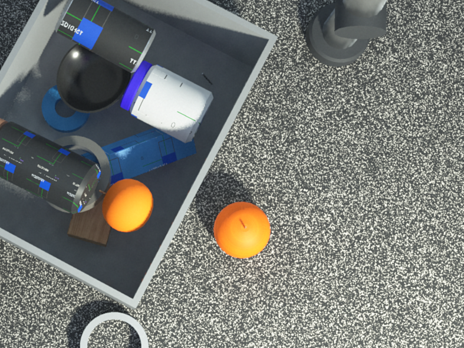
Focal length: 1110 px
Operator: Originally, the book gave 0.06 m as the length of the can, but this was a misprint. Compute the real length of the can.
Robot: ~0.12 m
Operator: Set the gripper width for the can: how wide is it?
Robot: ~0.06 m
